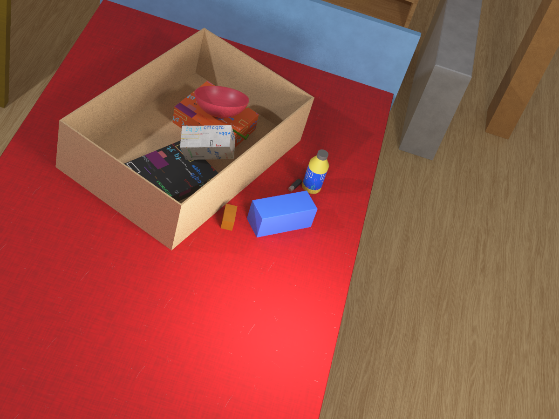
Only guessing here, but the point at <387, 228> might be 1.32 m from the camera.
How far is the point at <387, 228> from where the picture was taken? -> 3.81 m
